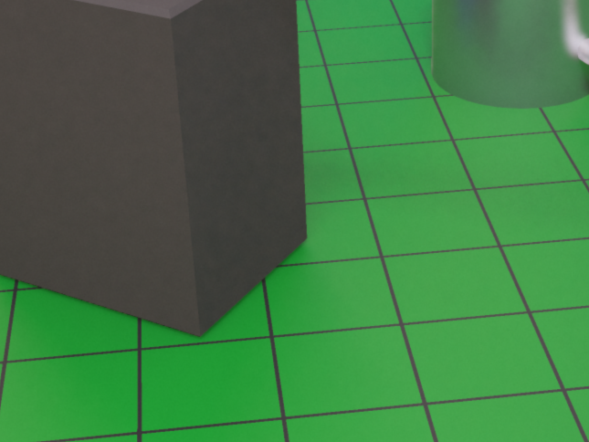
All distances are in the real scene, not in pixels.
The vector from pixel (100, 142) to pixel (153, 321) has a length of 0.067 m.
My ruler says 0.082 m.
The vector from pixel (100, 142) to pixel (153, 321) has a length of 0.082 m.
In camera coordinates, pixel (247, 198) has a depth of 0.577 m.
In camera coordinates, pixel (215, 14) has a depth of 0.524 m.
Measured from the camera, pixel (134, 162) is 0.542 m away.
